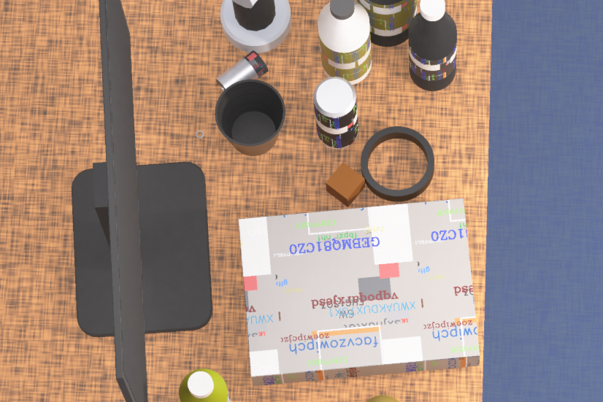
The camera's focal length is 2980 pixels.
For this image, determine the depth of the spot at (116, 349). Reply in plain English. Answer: 3.3 meters.
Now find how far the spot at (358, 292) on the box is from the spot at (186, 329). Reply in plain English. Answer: Just about 0.22 meters.
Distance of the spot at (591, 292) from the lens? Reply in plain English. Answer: 4.43 meters.
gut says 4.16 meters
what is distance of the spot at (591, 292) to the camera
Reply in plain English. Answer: Roughly 4.43 meters.
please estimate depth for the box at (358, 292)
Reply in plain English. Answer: 3.67 meters, roughly.
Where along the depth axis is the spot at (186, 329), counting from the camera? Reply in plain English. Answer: About 3.71 meters from the camera.
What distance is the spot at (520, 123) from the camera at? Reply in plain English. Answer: Depth: 4.51 meters.
